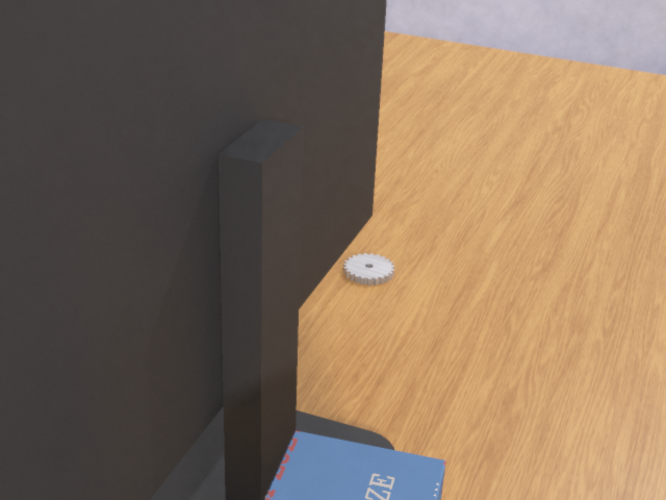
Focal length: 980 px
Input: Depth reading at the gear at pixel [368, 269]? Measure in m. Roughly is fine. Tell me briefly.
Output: It's about 0.95 m away.
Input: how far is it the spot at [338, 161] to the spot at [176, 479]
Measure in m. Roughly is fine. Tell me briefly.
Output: Estimated: 0.25 m.
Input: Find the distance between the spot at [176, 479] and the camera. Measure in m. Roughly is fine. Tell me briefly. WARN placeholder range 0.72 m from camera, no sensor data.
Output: It's roughly 0.69 m from the lens.
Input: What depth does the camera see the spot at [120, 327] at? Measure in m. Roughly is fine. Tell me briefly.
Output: Looks like 0.45 m.
